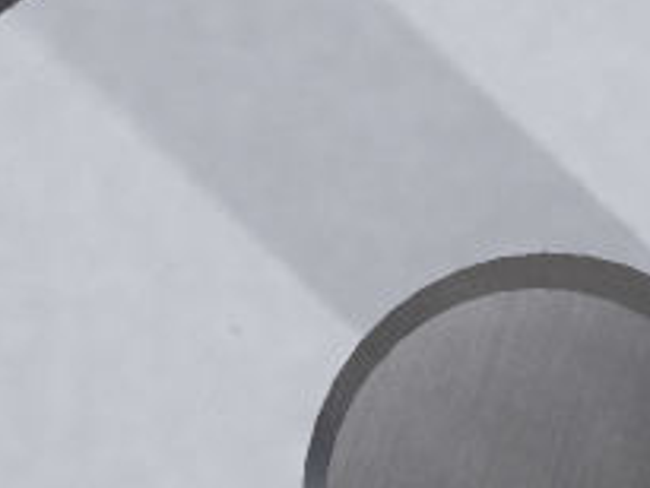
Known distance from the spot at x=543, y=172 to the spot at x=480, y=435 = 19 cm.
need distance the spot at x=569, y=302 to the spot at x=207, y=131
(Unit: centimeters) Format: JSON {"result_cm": 23.1}
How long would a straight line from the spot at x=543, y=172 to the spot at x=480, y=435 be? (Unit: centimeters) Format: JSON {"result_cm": 19}
